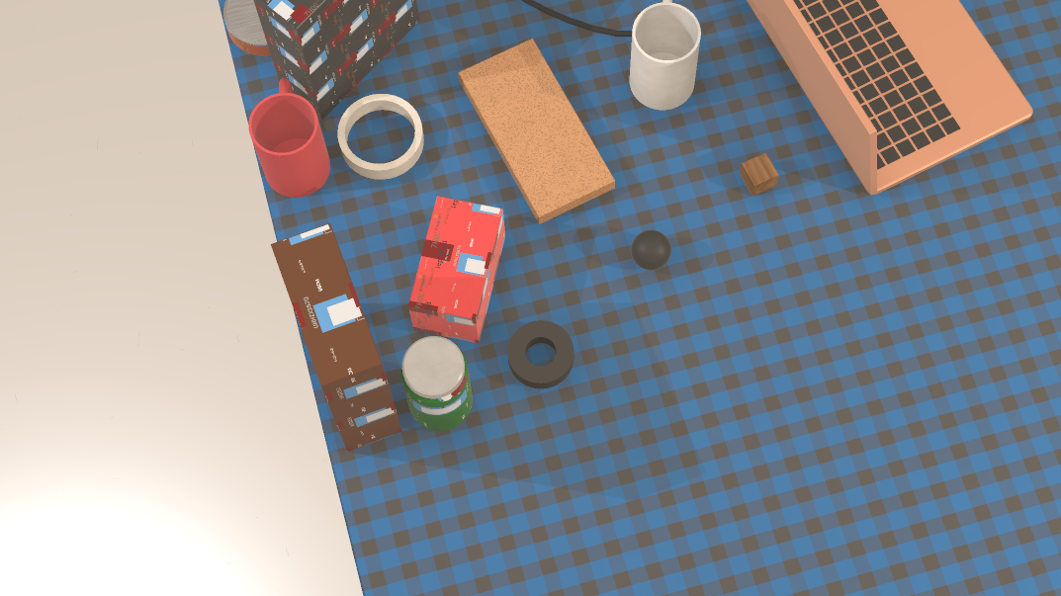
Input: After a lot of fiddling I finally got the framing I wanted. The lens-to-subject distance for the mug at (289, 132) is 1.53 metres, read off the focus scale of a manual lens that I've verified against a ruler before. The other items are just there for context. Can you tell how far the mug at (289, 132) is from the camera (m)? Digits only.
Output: 1.53
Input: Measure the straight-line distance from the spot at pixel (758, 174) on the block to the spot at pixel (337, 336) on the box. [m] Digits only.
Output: 0.39
